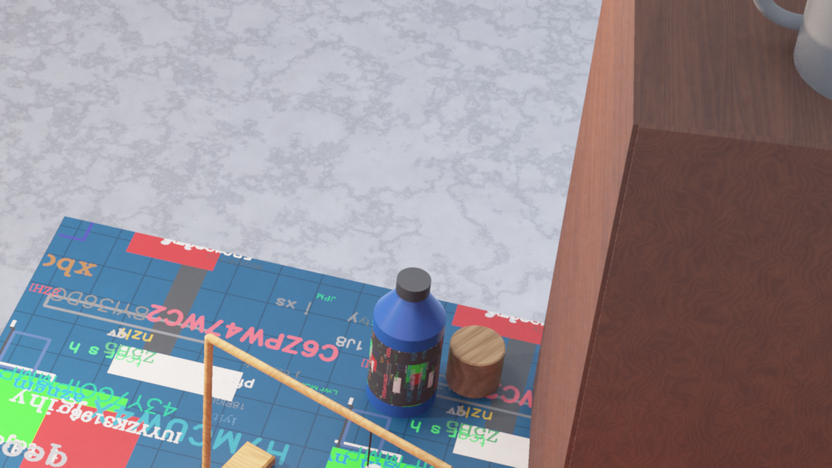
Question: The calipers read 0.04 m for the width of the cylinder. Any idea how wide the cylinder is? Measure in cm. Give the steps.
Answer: Actual size = 4.0 cm (from the question)
There's nothing to calculate: the width is 4.0 cm.
